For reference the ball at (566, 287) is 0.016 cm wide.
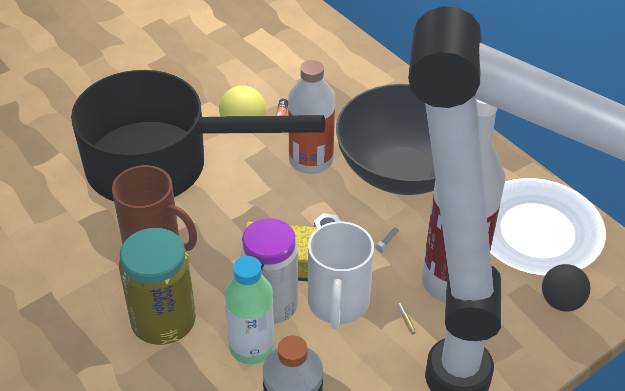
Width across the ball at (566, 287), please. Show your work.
0.016 cm can't be right, so I'll go by the picture.
Distance from the camera ≈ 116.6 cm
Edges: (542, 288), (590, 288)
Apparent size = 590 − 542 = 48 px
Focal length ≈ 980 px
Actual size = distance from the camera × apparent size / focal length = 116.6 × 48 / 980 = 5.7 cm
